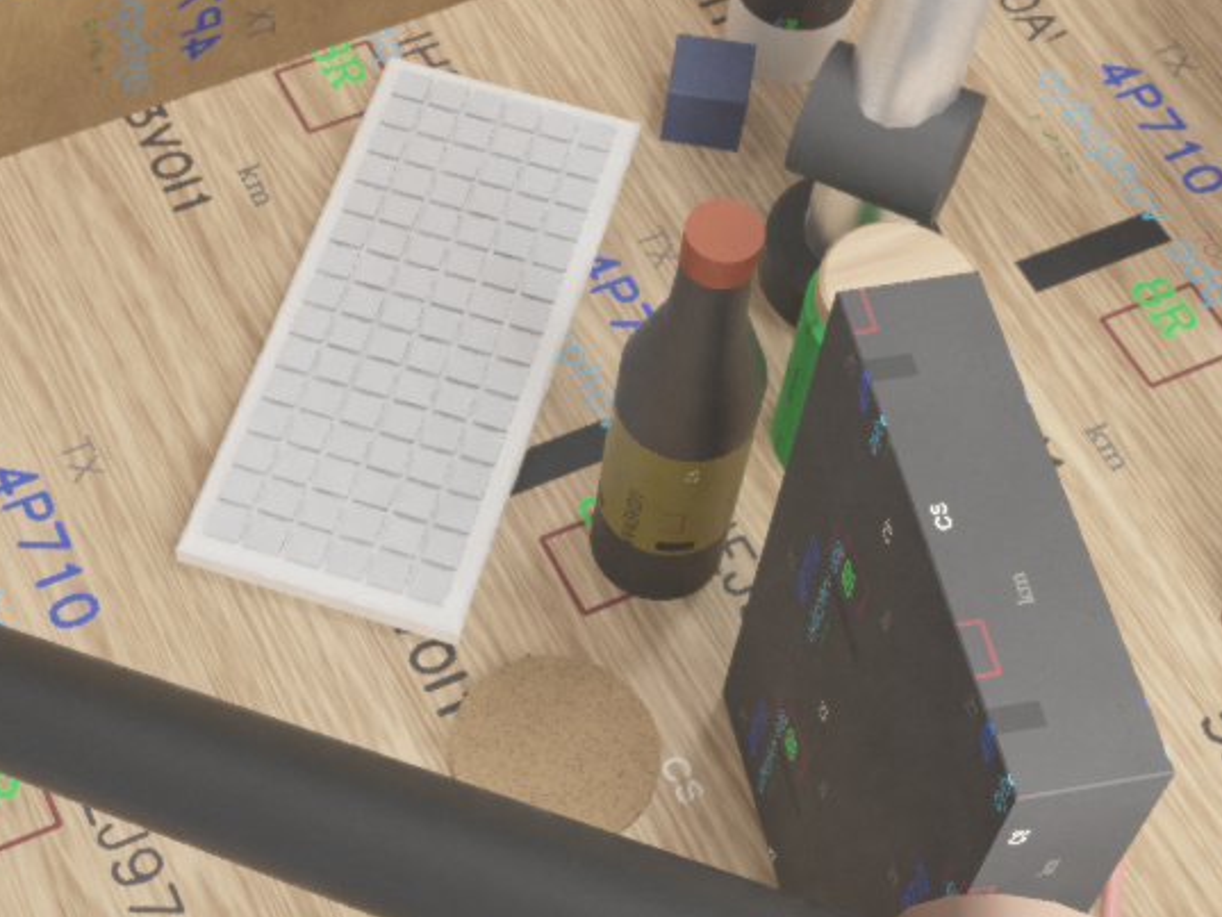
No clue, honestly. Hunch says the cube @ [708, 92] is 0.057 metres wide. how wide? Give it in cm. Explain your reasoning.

Distance ≈ 129.3 cm
Opposite edges: (670, 86), (746, 98)
Span in pixels = √((746 − 670)² + (98 − 86)²) = 77 px
Focal length ≈ 2680 px
True span = distance × span in pixels ÷ focal length = 129.3 × 77 ÷ 2680 = 3.7 cm
